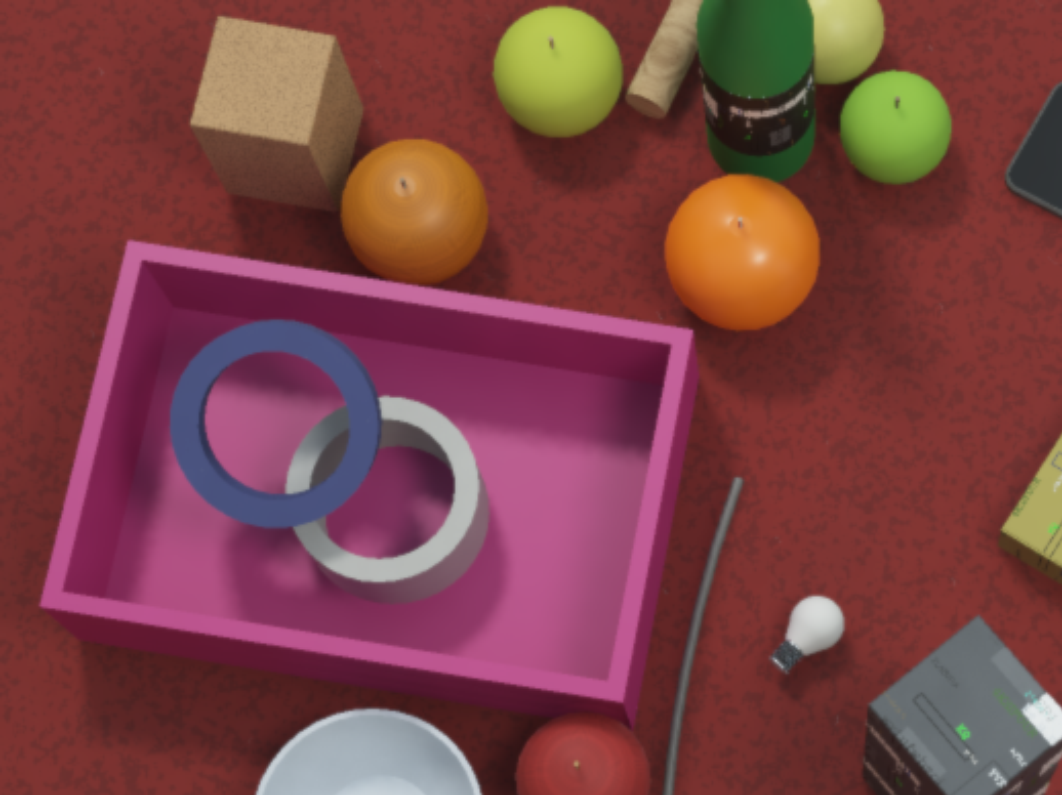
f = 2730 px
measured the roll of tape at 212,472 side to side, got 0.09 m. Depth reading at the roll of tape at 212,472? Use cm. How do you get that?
Actual size ≈ 9.0 cm (as stated)
Edges: (171, 424), (380, 424)
Apparent size = 380 − 171 = 209 px
Distance = focal length × actual size / apparent size = 2730 × 9.0 / 209 = 117.6 cm
